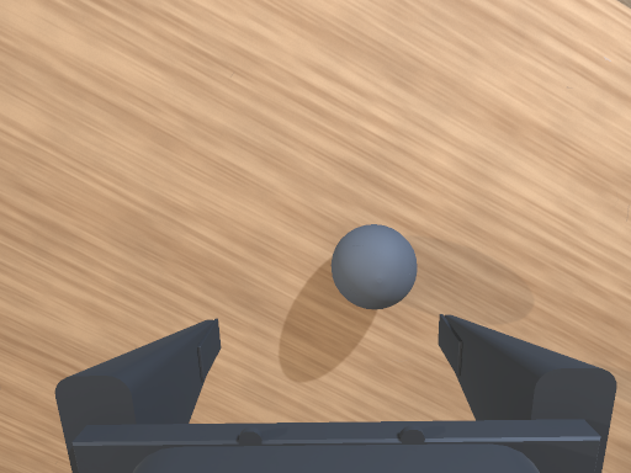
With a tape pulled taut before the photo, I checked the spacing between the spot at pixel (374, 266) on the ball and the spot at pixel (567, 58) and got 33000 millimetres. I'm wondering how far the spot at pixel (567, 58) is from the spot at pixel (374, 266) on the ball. That 33000 millimetres doesn't fit this picture. I'd estimate 174 millimetres.
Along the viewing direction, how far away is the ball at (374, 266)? ~196 millimetres
